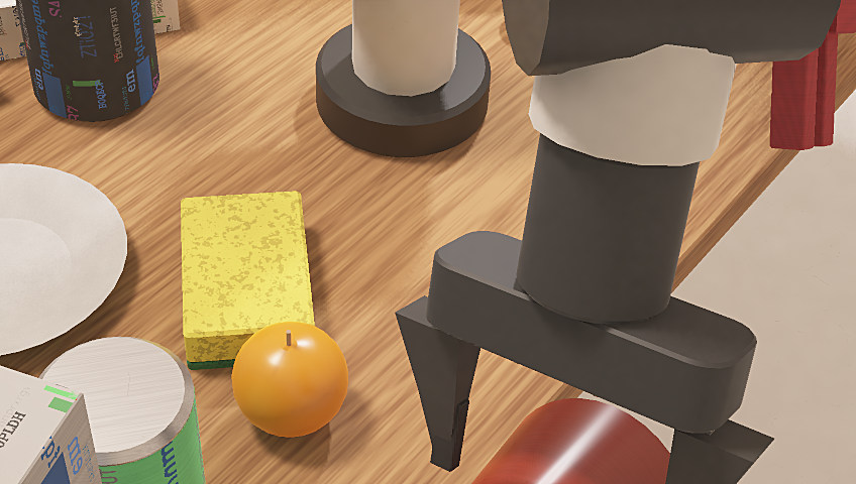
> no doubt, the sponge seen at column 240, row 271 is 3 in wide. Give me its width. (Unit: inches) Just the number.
3
